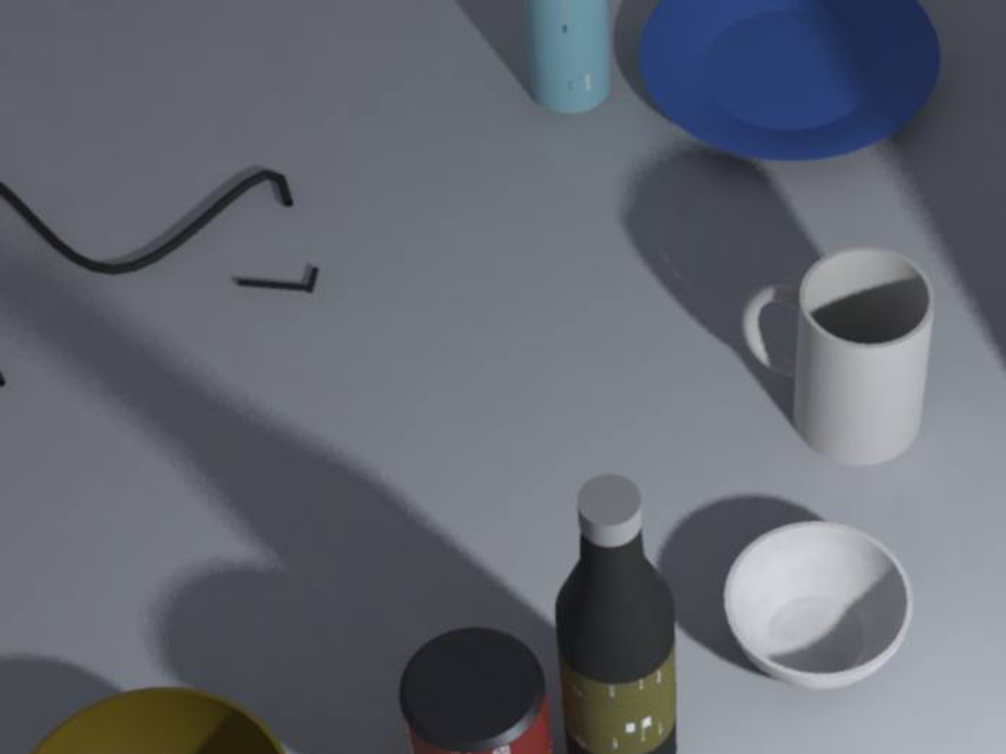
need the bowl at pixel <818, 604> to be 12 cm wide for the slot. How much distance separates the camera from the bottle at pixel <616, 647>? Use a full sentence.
The scene depth at the bottle at pixel <616, 647> is 118 cm.

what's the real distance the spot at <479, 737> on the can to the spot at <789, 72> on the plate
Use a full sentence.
The segment joining the spot at <479, 737> on the can and the spot at <789, 72> on the plate has a length of 60.7 cm.

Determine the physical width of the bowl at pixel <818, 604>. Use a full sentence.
The bowl at pixel <818, 604> has a width of 10.2 cm.

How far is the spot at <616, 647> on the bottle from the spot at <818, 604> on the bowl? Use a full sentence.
The vector from the spot at <616, 647> on the bottle to the spot at <818, 604> on the bowl has a length of 21.3 cm.

